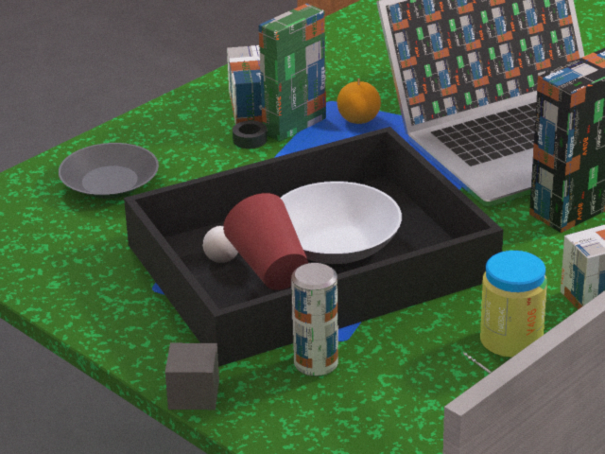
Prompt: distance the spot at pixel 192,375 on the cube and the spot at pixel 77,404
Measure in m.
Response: They're about 1.11 metres apart.

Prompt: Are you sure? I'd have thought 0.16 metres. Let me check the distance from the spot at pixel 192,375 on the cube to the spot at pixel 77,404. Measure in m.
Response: 1.11 metres or so.

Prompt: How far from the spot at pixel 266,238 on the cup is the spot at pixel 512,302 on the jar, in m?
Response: My estimate is 0.32 metres.

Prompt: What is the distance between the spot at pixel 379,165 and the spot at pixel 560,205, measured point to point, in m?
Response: My estimate is 0.28 metres.

